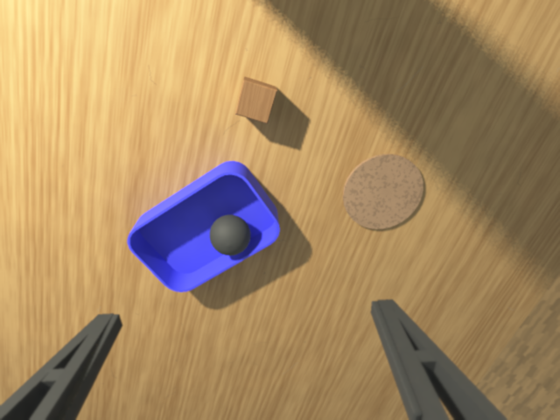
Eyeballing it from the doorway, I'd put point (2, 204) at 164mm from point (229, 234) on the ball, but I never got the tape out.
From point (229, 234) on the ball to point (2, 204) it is 241mm.
